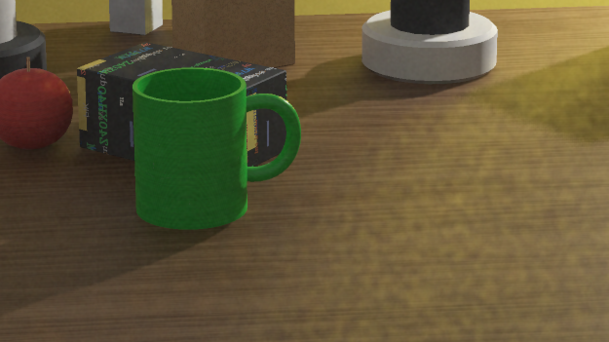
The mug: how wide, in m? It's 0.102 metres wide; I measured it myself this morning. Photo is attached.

0.102

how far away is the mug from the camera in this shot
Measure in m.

1.033

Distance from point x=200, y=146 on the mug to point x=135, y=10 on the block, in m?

0.416

